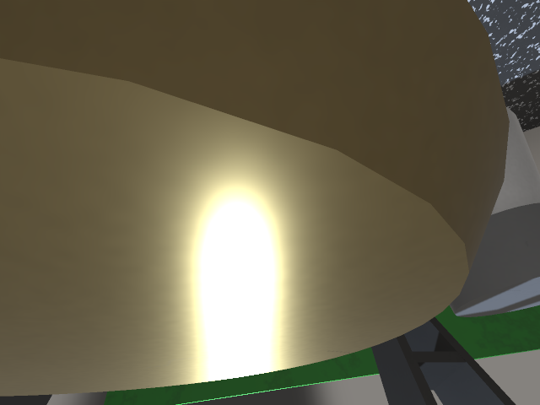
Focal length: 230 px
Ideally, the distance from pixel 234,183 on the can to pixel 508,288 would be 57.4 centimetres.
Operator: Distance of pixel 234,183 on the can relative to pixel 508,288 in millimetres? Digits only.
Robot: 61
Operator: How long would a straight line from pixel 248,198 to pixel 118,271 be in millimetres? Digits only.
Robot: 6
